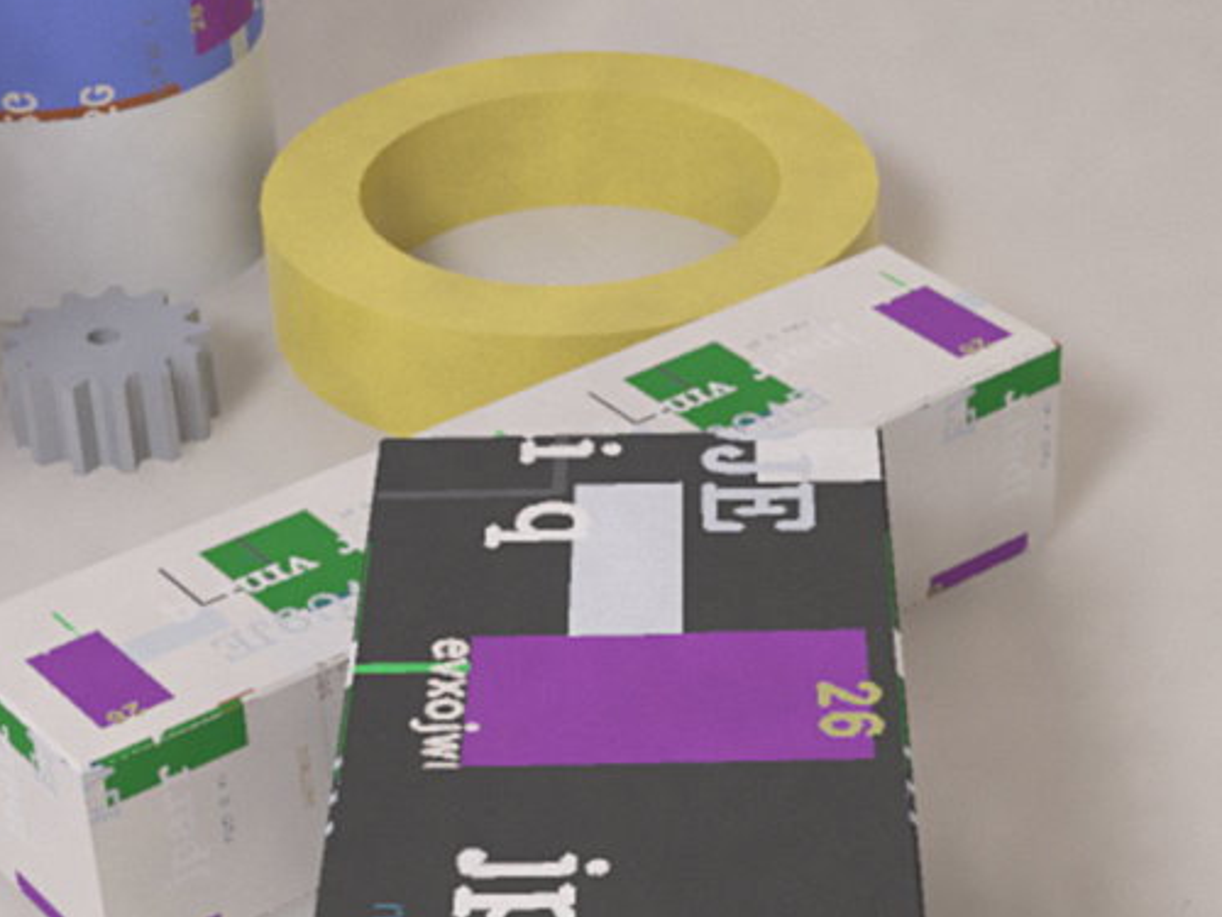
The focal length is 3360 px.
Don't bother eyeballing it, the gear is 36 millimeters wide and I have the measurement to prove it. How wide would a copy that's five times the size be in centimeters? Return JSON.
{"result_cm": 18}
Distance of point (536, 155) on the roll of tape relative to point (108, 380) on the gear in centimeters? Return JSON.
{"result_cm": 11.6}
